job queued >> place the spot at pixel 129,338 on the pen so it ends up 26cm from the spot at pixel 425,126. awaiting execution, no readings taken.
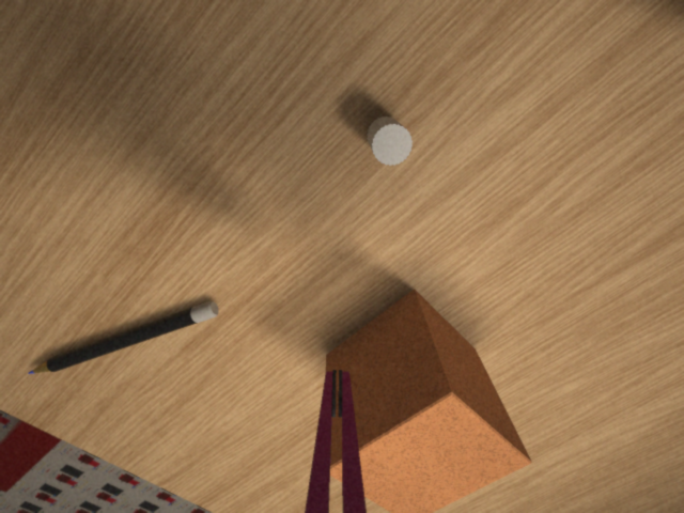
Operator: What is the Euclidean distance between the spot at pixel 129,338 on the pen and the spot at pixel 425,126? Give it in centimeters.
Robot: 21.6cm
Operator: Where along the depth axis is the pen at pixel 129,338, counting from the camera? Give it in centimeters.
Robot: 23cm
